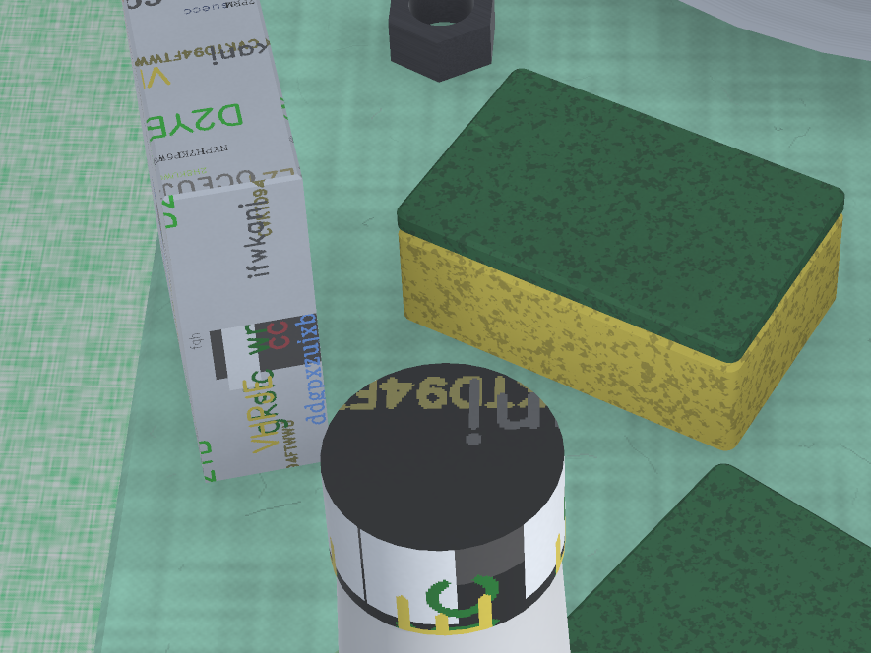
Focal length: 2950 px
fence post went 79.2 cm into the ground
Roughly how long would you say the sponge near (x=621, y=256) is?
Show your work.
Depth ≈ 67.4 cm
Endpoints: (428, 172), (812, 332)
Apparent size = sqrt((812 - 428)^2 + (332 - 172)^2) = 416 px
Actual size = depth * apparent size / focal length = 67.4 * 416 / 2950 = 9.5 cm
